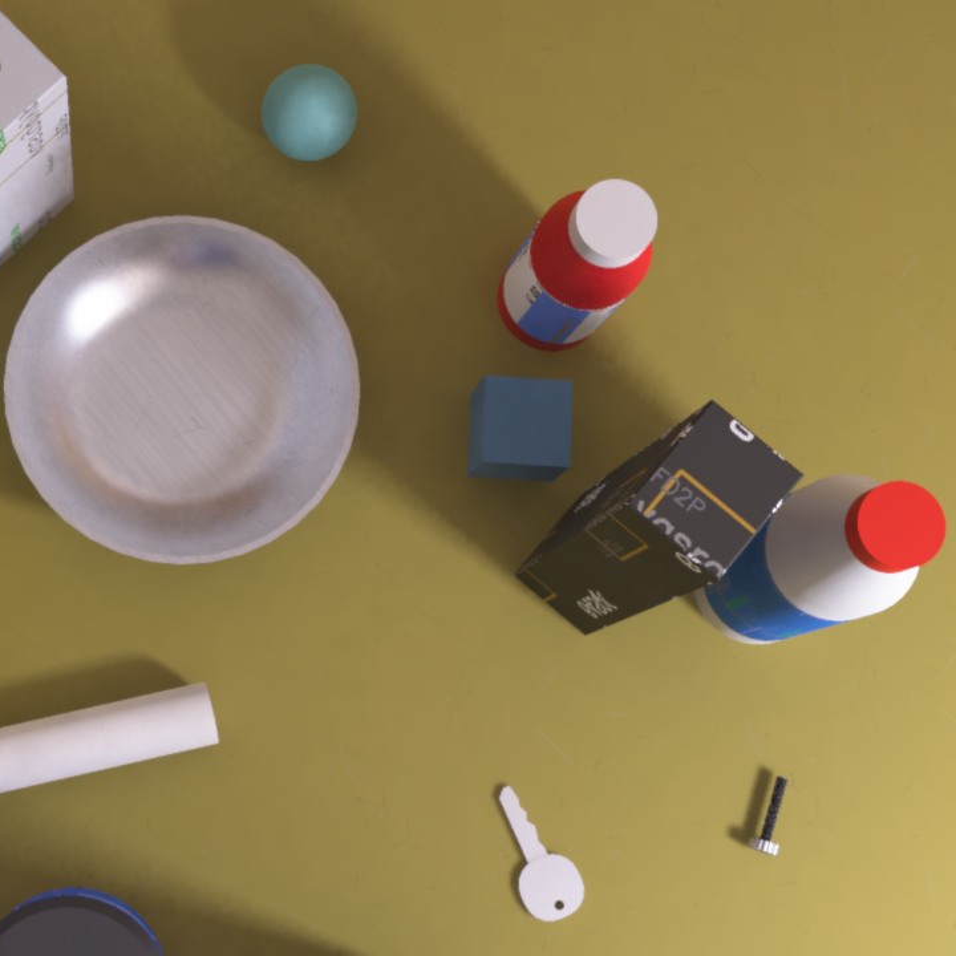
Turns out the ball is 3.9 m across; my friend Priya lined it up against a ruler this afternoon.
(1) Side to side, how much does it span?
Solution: I think there's been a mix-up: it looks like 3.9 centimeters, not 3.9 m.
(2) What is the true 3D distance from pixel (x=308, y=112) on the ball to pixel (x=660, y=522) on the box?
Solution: About 26.4 centimeters
